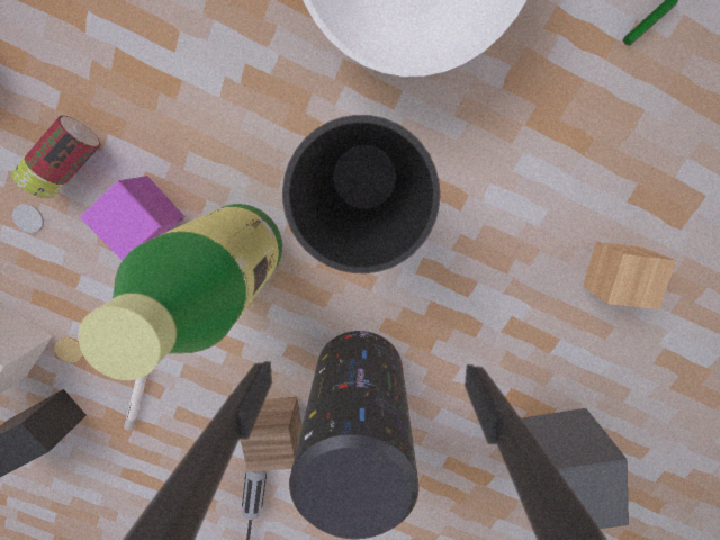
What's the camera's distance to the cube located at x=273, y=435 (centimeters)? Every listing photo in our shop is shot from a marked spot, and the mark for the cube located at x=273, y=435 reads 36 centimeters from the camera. 36 centimetres
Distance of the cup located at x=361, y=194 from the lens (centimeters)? 33.5 centimetres
